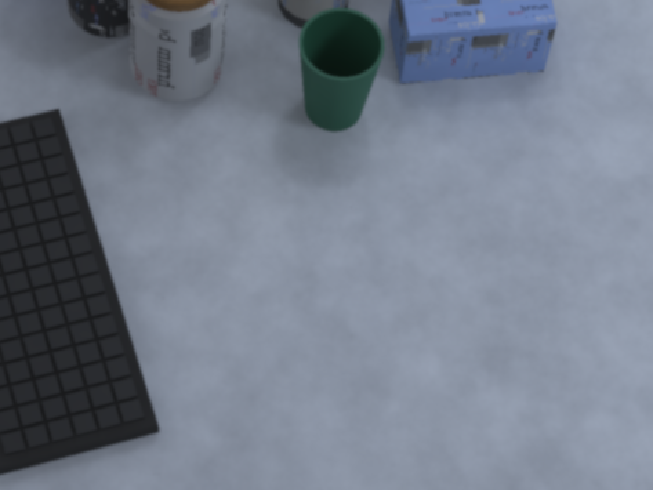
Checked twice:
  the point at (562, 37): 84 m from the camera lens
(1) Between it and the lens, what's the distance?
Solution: I think there's been a mix-up: it looks like 2.07 m, not 84 m.
